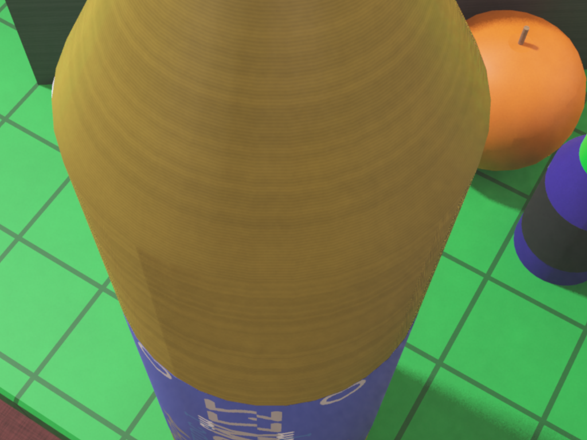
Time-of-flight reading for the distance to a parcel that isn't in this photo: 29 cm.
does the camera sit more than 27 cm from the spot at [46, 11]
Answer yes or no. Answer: Yes
